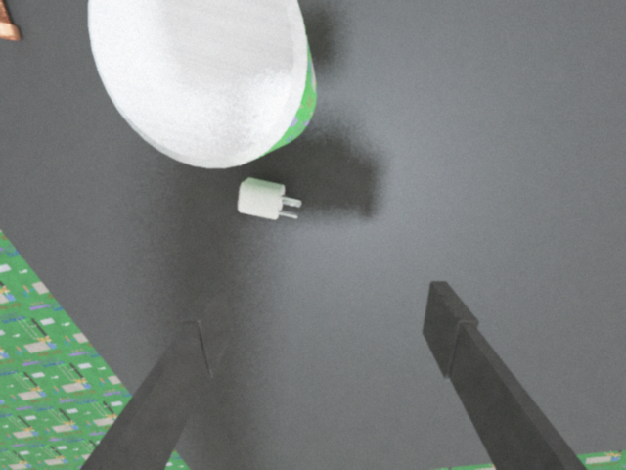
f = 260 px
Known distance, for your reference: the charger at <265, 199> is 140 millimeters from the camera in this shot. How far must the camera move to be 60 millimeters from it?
80 millimeters
